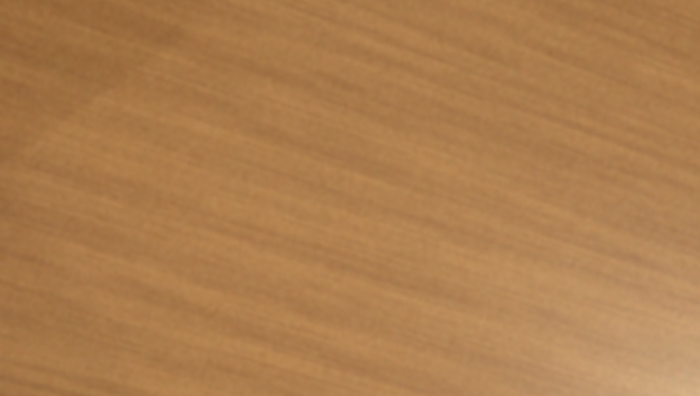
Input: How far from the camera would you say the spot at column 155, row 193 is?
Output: About 23 centimetres
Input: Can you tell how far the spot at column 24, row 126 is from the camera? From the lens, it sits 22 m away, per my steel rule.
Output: It looks closer to 22 centimetres, so I'd double-check that 22 m.
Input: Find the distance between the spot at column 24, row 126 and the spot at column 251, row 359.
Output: About 7 centimetres
